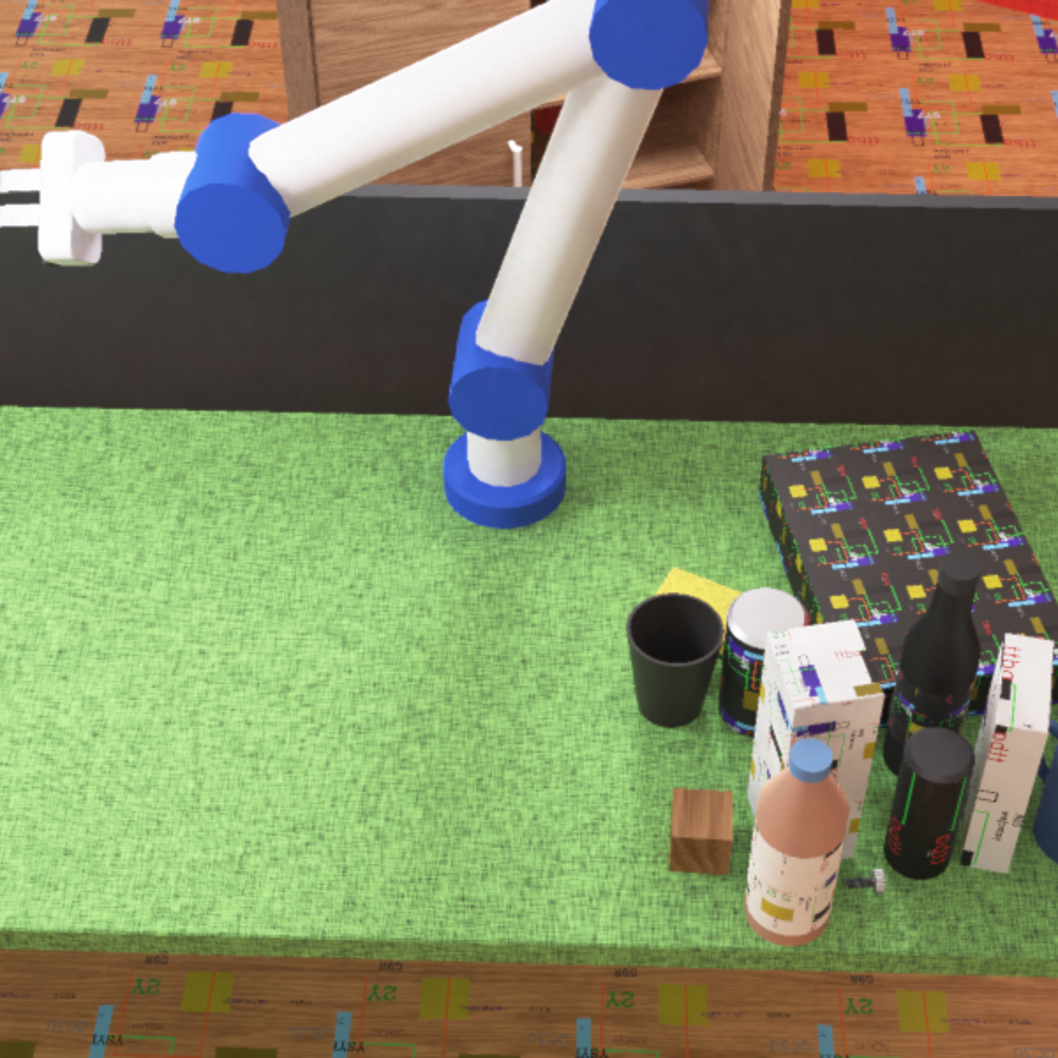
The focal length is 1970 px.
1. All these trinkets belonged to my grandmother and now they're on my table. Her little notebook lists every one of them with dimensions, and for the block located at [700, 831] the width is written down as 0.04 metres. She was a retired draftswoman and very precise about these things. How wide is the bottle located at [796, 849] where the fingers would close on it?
The width of the bottle located at [796, 849] is 0.06 metres.
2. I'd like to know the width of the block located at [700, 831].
The physical width of the block located at [700, 831] comes out to 0.04 metres.
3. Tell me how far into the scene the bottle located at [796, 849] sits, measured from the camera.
The bottle located at [796, 849] sits 1.22 metres from the camera.
